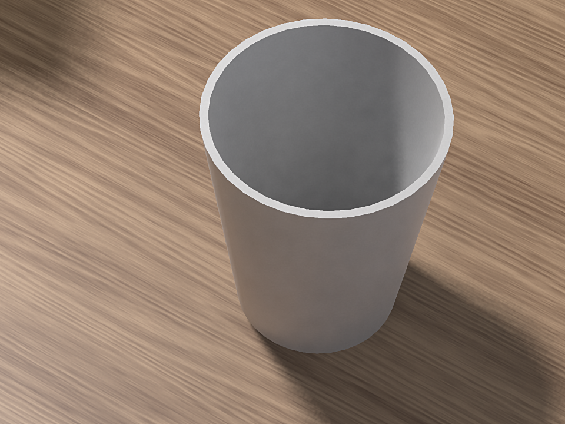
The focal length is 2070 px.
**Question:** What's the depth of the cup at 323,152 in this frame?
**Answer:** The distance between the lens and the cup at 323,152 is 76.7 cm.

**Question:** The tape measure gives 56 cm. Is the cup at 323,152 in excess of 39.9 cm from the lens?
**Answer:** yes

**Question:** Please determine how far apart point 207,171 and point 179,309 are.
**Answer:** A straight line from point 207,171 to point 179,309 would be 4.8 cm long.

